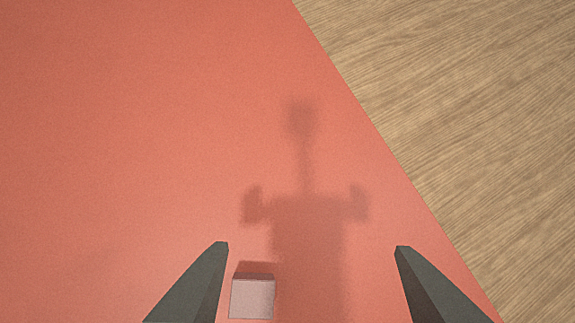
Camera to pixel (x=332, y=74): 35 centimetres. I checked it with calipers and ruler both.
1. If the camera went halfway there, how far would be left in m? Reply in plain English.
Going by the figure you gave, it's 0.175 m.
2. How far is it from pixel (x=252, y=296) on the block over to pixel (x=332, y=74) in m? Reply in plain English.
Straight line: 0.285 m.
